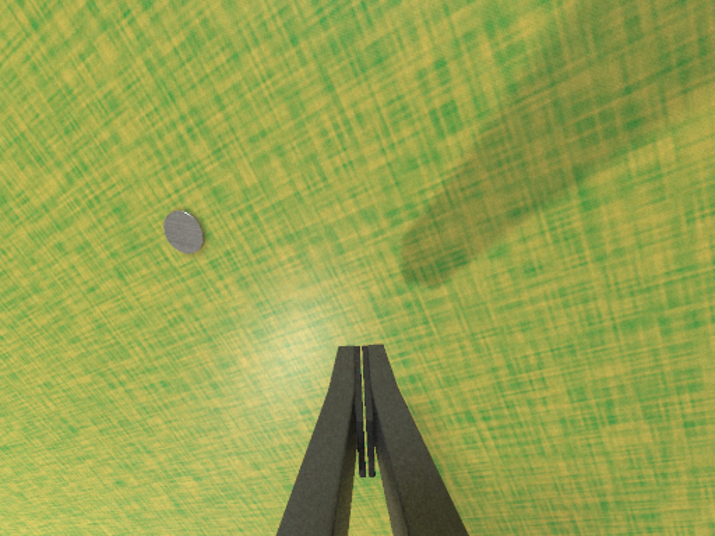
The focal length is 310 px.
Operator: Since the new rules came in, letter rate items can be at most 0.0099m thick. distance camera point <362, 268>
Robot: 0.14m
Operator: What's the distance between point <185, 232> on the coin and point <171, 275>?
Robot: 0.03m
